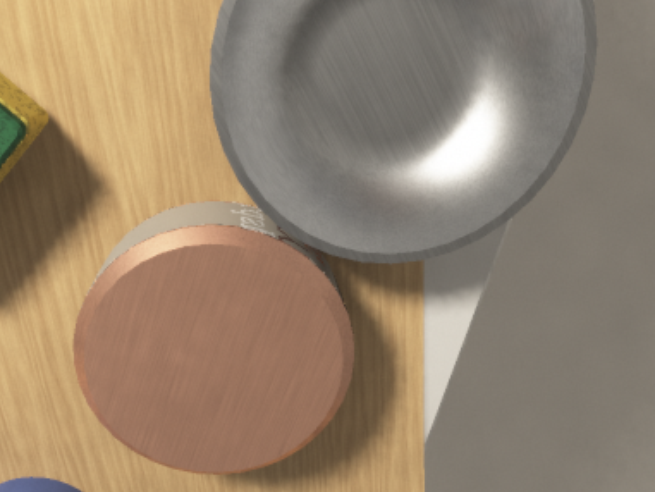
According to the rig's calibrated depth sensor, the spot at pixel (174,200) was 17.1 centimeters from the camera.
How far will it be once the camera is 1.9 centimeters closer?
15.2 centimeters
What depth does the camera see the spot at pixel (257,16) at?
about 14.8 centimeters
